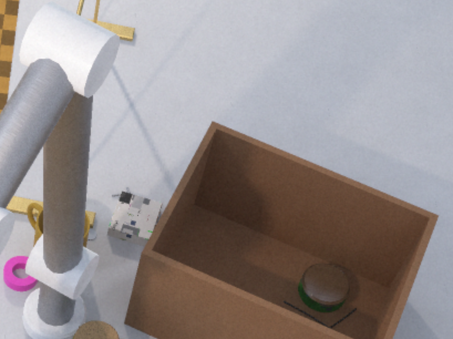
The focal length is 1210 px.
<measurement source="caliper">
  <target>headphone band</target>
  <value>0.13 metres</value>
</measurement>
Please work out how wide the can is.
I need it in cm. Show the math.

Depth ≈ 209.4 cm
Endpoints: (302, 277), (345, 298)
Apparent span = √((345 − 302)² + (298 − 277)²) = 48 px
Physical span = depth × apparent span ÷ focal length = 209.4 × 48 ÷ 1210 = 8.3 cm
